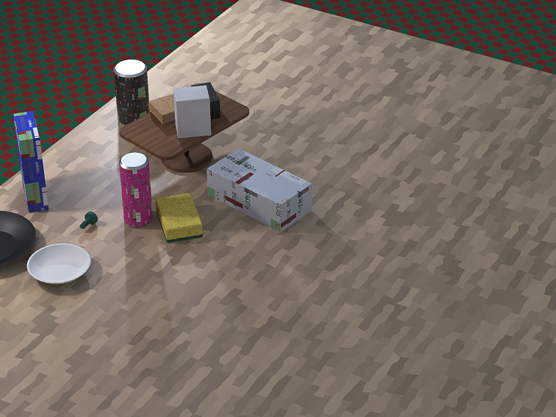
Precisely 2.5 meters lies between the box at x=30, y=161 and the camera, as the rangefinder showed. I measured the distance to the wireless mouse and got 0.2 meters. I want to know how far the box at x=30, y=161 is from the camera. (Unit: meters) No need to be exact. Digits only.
2.5
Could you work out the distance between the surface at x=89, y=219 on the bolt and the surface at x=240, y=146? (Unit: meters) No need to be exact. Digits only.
0.4
